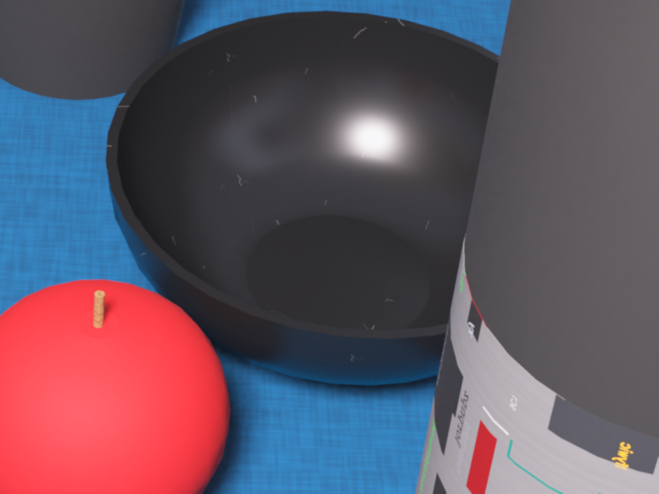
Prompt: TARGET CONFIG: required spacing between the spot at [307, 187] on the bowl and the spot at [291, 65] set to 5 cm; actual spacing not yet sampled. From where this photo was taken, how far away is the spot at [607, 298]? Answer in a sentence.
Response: It's about 38 cm away.

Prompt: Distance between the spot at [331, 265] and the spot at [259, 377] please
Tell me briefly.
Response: Close to 5 cm.

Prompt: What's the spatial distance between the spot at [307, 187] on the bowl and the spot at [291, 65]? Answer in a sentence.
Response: I get 4 cm.

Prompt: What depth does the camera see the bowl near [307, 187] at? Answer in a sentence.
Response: That's 66 cm.

